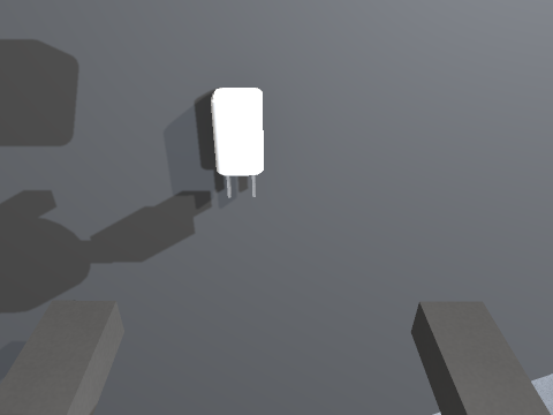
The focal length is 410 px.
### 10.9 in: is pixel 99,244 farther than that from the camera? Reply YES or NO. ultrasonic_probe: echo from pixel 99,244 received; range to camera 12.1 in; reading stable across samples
YES

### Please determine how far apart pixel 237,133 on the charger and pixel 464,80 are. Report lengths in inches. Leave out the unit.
5.6

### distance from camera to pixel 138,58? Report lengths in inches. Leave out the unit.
9.4

